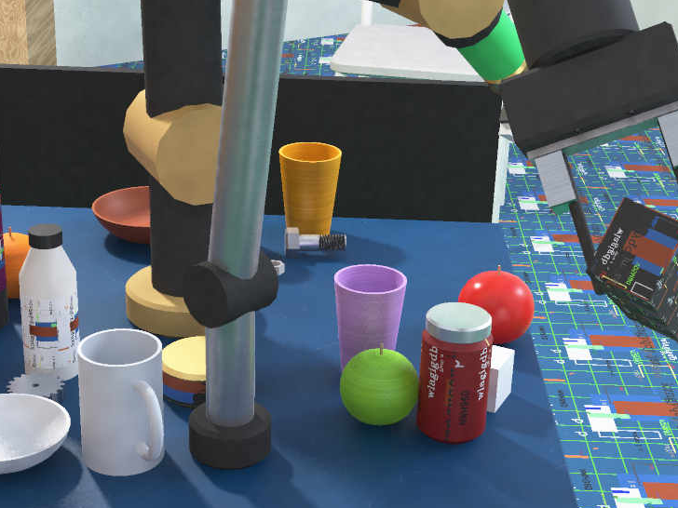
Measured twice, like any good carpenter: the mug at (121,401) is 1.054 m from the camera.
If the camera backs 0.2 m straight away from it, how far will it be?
1.254 m
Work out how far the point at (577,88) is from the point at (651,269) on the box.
About 0.154 m
